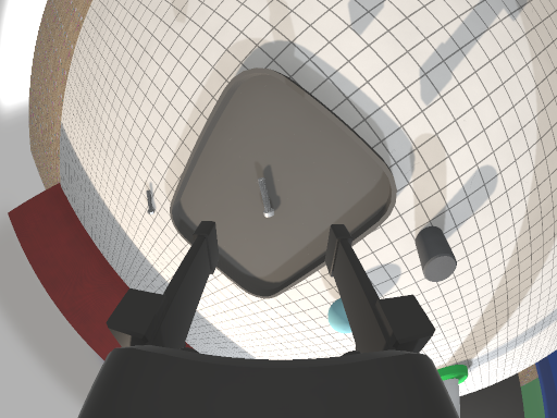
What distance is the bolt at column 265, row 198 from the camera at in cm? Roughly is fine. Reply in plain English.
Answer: Approximately 18 cm.
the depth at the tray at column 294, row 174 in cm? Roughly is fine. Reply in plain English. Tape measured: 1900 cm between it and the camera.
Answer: About 17 cm, going by the photo. Is 1900 cm a typo?
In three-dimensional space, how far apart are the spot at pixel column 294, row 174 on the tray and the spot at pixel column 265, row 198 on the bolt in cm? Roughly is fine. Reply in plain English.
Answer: I'd say 3 cm.
